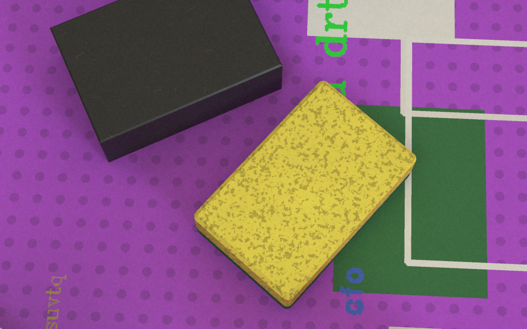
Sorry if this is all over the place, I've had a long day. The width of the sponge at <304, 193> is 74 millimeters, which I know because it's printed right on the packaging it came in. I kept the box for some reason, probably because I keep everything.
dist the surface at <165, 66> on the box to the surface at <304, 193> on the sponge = 109 millimeters.
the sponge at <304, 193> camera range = 596 millimeters.
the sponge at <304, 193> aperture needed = 74 millimeters.
